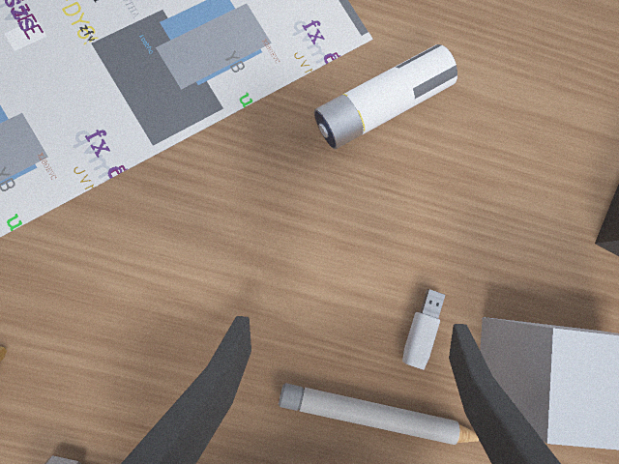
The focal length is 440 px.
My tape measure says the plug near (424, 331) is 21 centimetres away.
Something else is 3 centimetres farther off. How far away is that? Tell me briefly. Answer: It works out to 24 centimetres.
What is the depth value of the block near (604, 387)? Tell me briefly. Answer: Relative to the camera, the block near (604, 387) sits at a depth of 16 centimetres.
